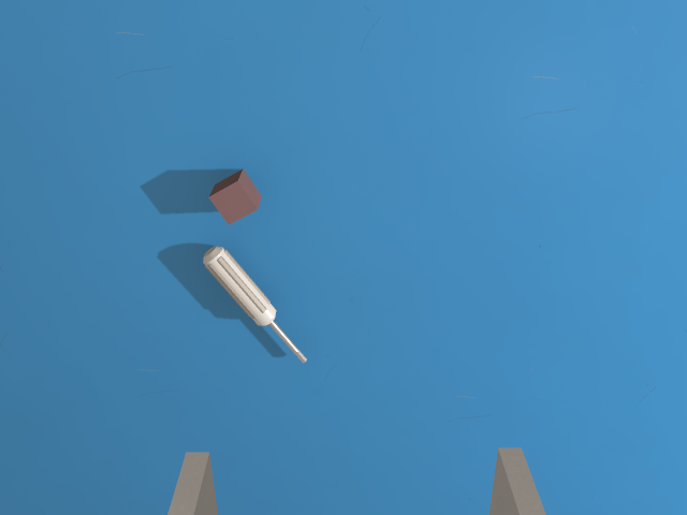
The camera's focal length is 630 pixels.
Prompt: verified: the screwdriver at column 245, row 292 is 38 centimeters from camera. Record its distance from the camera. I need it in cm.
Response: 38 centimeters

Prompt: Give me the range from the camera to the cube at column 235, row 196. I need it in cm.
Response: around 34.6 centimeters

